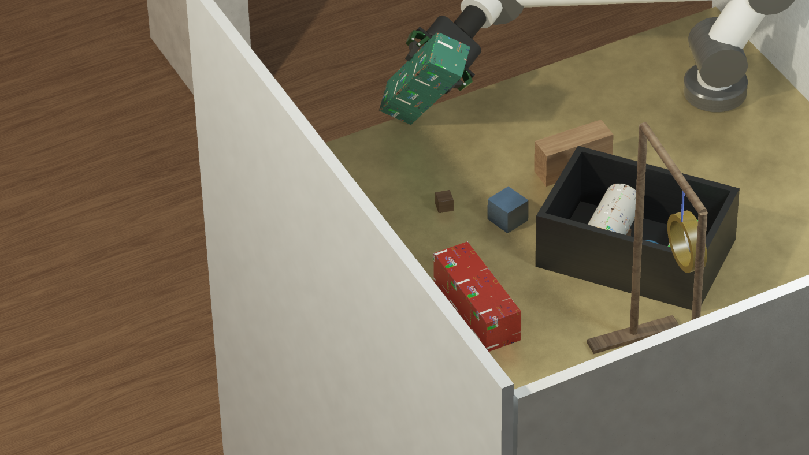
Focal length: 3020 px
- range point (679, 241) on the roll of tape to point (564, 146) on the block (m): 0.6
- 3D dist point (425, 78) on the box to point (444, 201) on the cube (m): 0.23
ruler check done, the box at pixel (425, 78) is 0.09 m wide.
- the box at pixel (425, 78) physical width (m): 0.09
